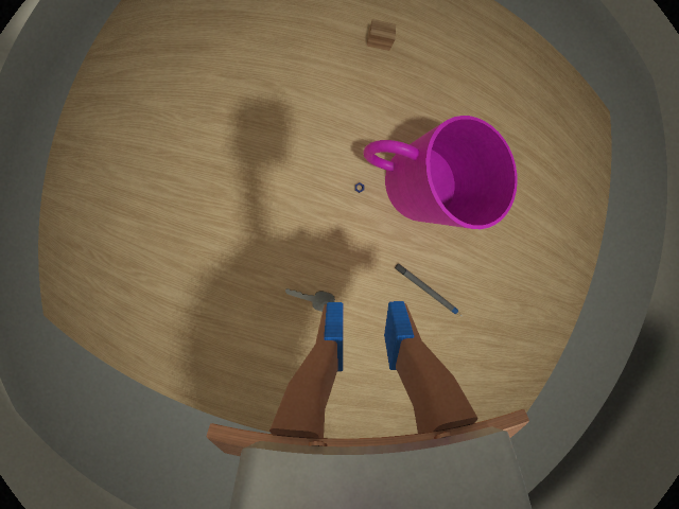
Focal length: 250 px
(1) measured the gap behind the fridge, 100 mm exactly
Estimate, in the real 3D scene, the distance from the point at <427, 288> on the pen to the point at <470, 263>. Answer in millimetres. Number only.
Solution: 71
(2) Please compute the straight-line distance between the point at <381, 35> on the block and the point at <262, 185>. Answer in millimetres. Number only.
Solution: 225
